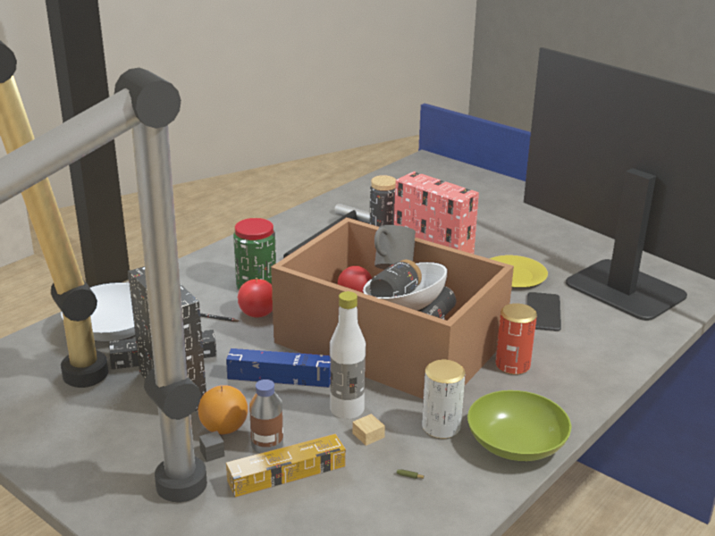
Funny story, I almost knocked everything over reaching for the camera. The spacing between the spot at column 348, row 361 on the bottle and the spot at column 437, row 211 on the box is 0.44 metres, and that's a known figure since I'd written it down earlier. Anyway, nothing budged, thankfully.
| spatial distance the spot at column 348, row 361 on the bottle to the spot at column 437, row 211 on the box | 0.44 metres |
